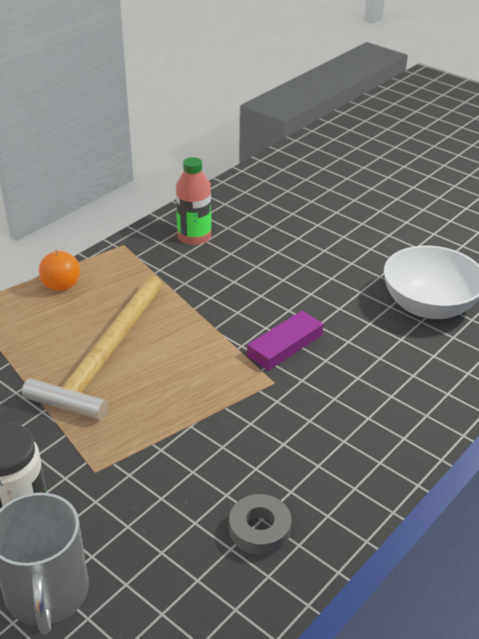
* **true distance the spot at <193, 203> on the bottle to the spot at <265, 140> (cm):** 120.4
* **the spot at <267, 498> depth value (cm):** 100.5
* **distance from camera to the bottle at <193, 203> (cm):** 138.8
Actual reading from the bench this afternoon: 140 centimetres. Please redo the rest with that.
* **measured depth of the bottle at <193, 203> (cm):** 140
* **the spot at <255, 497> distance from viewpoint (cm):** 101.5
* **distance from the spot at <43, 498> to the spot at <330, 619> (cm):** 36.5
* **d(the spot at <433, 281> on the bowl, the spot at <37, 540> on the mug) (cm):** 72.4
